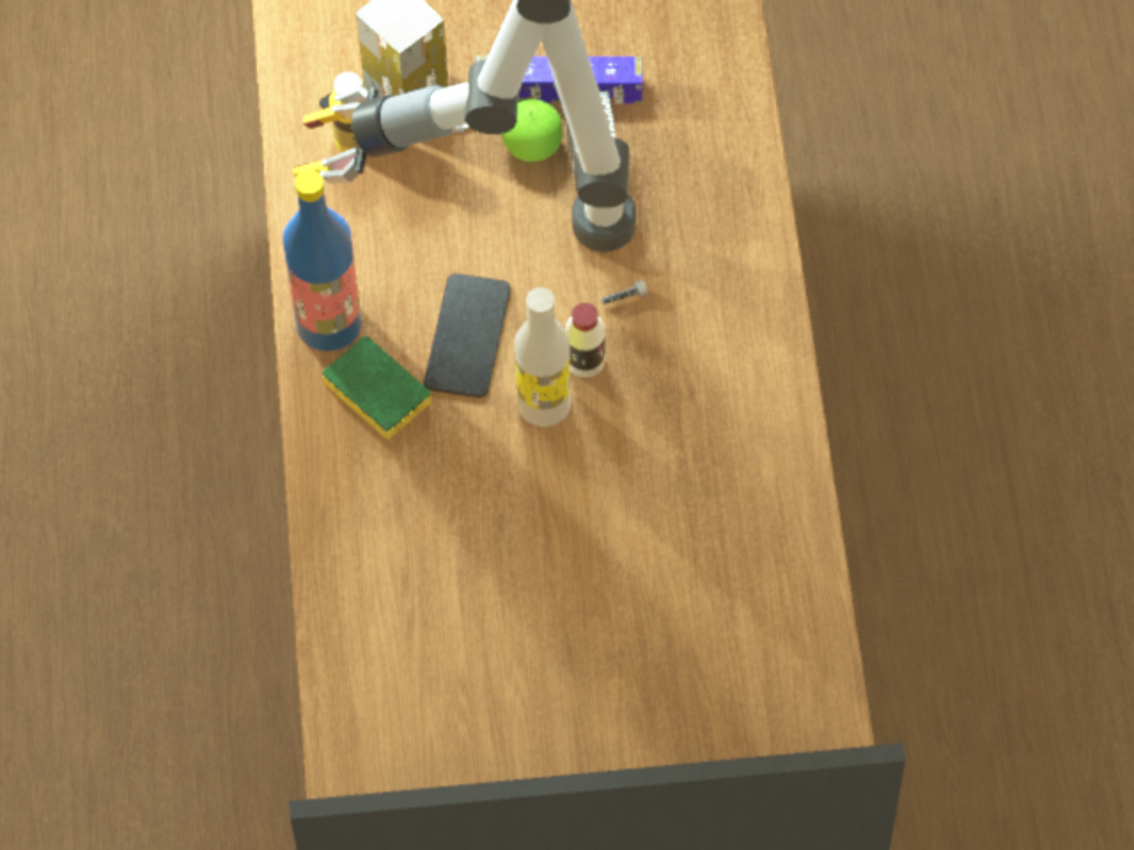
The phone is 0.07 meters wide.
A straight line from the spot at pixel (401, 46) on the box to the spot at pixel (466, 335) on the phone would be 0.32 meters long.
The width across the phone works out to 0.07 meters.
